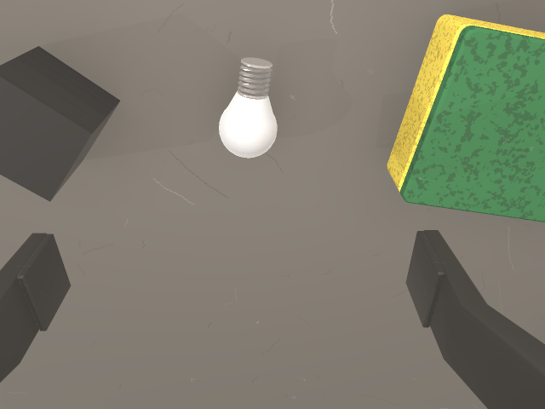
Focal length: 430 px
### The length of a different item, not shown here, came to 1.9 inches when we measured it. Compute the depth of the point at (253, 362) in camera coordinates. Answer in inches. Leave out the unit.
10.3

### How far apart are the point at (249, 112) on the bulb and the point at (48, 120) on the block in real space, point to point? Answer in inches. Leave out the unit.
2.7

